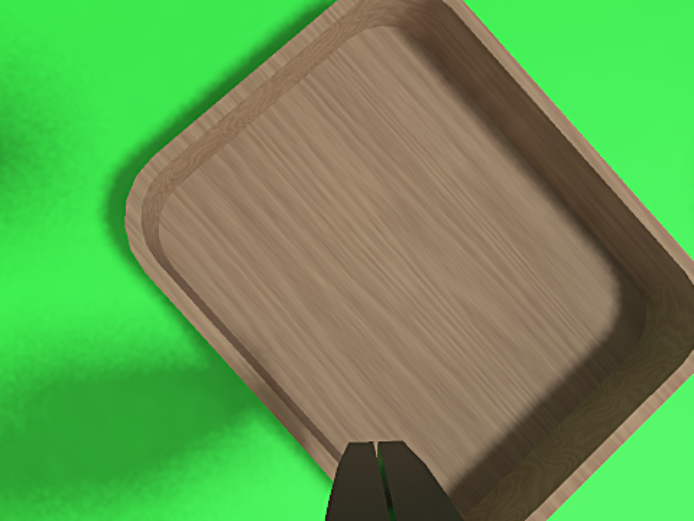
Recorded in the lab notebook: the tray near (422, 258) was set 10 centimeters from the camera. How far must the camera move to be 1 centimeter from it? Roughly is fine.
9 centimeters
